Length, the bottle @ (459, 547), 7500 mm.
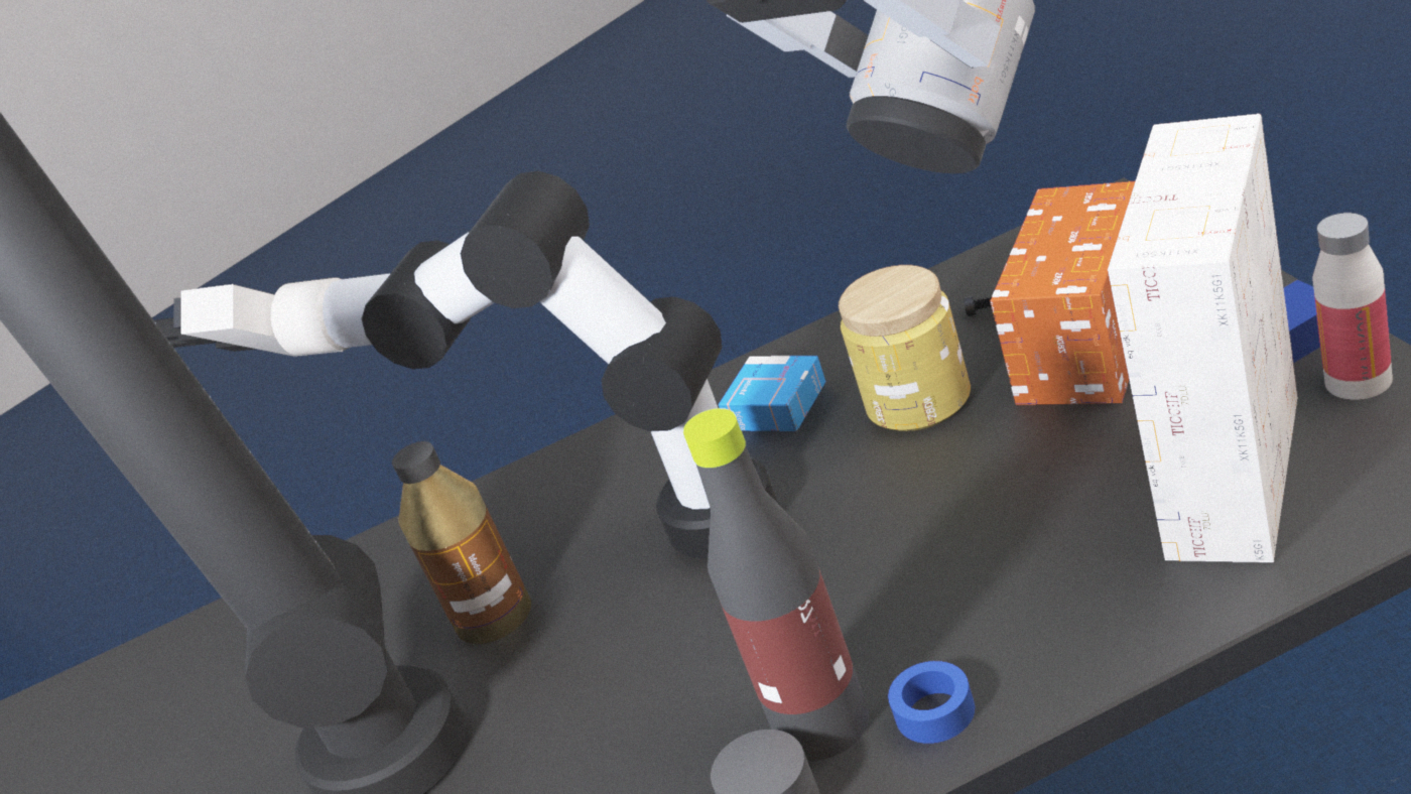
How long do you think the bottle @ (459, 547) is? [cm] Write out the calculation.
7500 mm can't be right, so I'll go by the picture.
Distance: about 111.7 cm
Opposite edges: (407, 445), (502, 636)
Apparent size = sqrt((502 - 407)^2 + (636 - 445)^2) = 213 px
Focal length: about 1610 px
Physical size = distance * apparent size / focal length = 111.7 * 213 / 1610 = 14.8 cm
